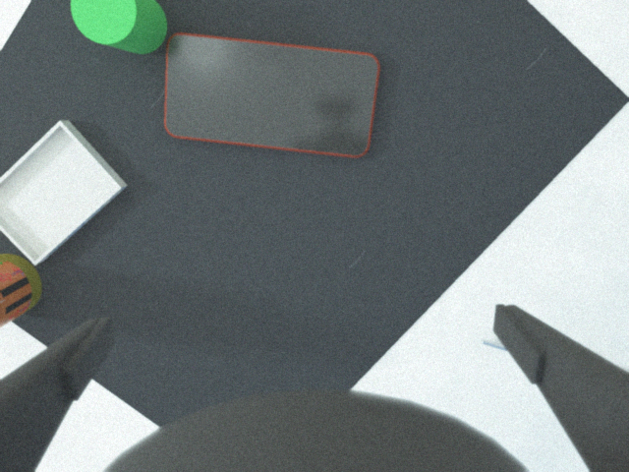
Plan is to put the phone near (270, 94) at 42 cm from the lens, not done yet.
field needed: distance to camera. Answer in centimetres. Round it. Approximately 38 cm
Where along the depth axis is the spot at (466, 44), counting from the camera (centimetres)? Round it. Approximately 37 cm
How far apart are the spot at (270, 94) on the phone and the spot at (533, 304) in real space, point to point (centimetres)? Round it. Approximately 28 cm
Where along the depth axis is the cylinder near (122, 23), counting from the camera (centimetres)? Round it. Approximately 32 cm
